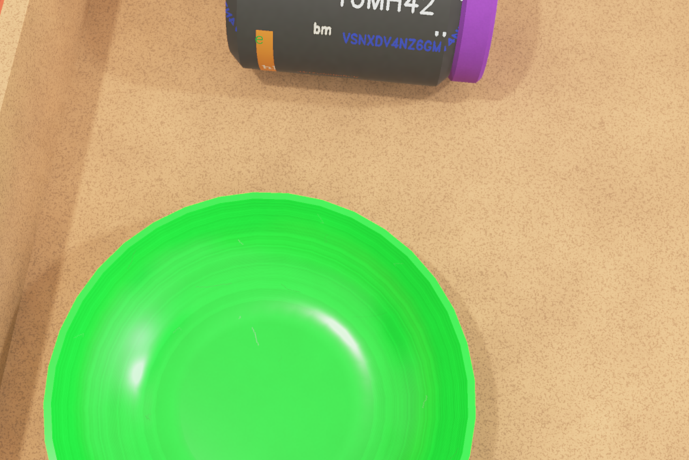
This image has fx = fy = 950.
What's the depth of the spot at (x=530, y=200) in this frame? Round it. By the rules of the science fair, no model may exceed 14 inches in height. Approx. 18 inches
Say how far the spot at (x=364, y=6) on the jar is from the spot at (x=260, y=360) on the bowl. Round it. Approx. 6 inches
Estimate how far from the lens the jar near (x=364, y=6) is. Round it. Approx. 16 inches
